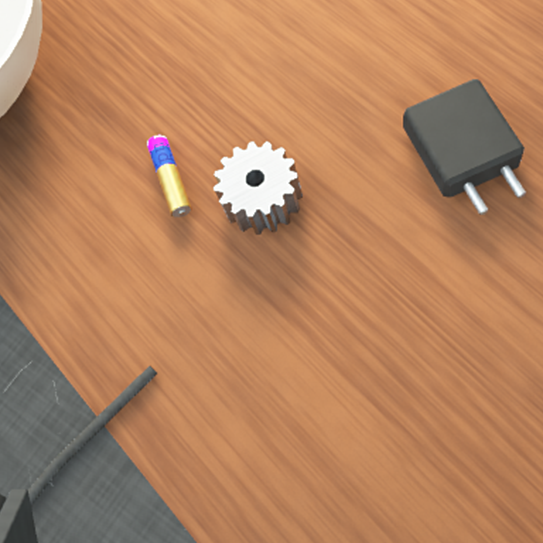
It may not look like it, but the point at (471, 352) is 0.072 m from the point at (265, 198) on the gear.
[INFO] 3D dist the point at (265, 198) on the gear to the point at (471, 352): 0.072 m
